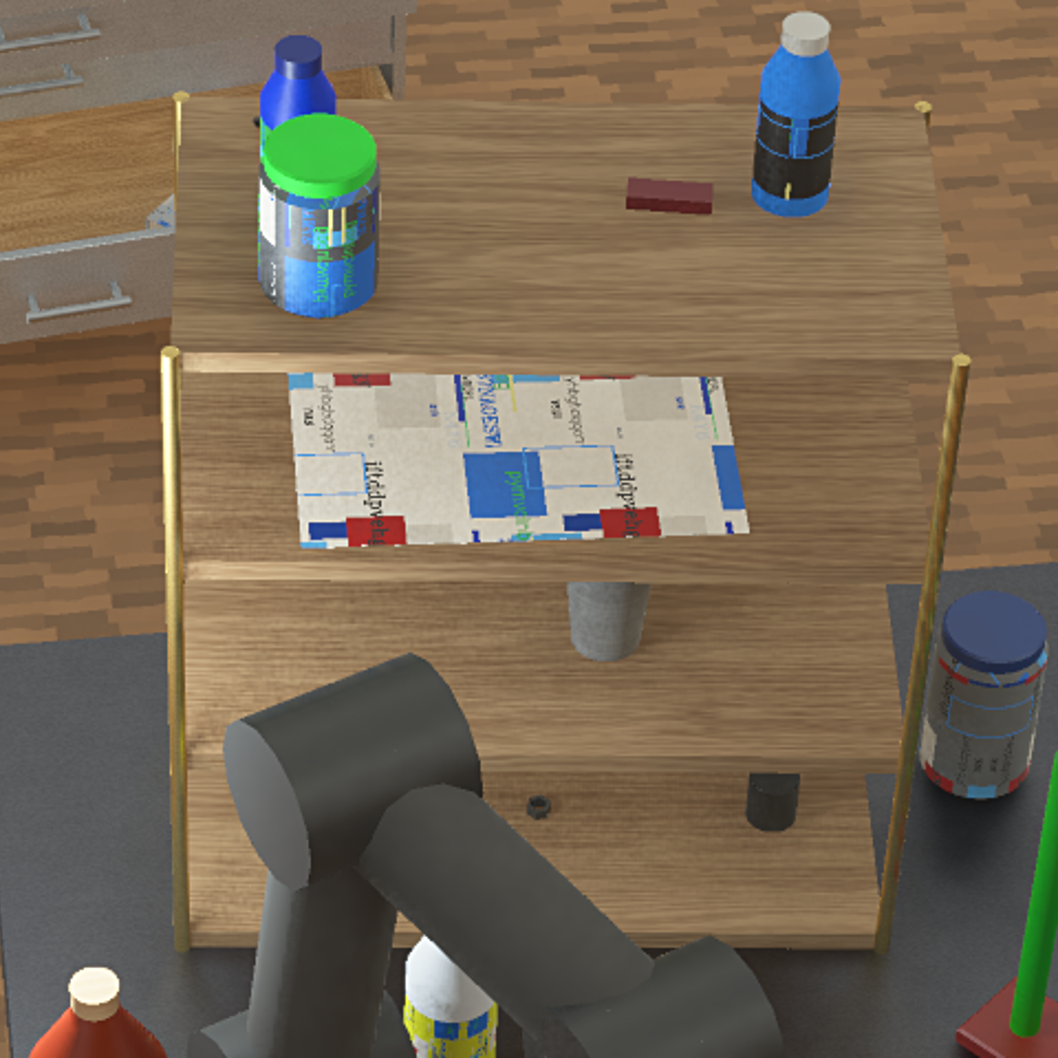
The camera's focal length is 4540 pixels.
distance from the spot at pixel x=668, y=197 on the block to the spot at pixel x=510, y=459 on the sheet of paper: 0.22 m.
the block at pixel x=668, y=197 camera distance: 2.96 m.
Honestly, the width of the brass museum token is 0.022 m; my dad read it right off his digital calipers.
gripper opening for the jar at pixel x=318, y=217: 0.07 m.
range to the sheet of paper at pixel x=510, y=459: 3.05 m.
